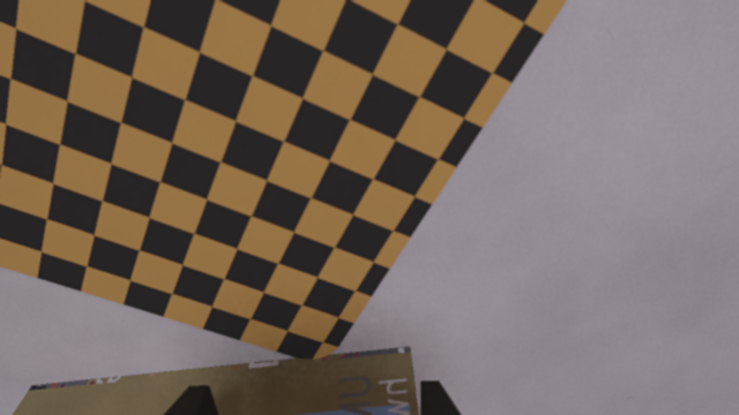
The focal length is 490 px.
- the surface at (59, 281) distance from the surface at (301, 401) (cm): 7.8
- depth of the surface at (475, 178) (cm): 12.8
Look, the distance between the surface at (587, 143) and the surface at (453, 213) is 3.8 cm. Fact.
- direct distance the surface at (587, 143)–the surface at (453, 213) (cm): 3.8
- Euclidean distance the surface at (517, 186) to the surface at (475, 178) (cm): 1.2
